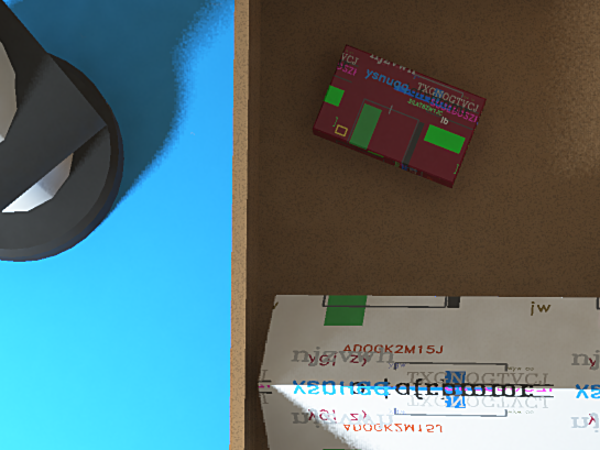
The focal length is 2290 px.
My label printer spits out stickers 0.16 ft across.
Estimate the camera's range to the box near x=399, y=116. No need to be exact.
4 ft or so.
